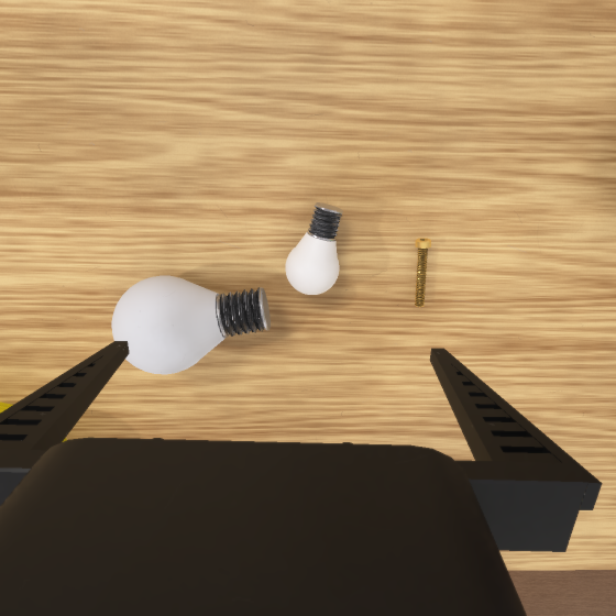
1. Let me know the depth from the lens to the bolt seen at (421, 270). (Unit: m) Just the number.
0.273
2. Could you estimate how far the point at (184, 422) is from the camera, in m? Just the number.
0.322
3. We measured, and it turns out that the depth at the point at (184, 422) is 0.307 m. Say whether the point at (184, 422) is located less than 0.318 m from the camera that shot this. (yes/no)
Yes
